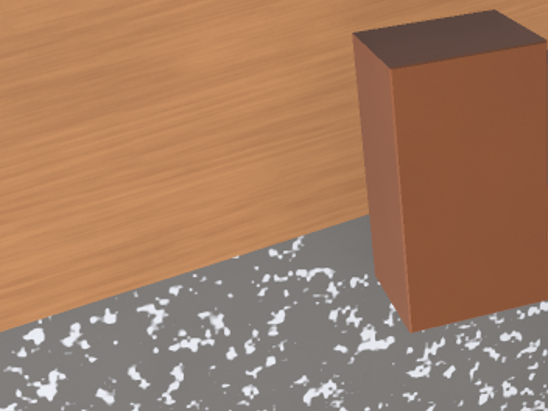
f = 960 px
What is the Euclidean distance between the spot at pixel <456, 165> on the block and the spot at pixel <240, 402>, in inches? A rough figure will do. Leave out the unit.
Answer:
4
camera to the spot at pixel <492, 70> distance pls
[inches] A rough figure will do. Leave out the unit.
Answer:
8
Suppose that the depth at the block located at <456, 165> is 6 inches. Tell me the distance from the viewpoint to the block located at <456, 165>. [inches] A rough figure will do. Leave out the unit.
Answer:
6
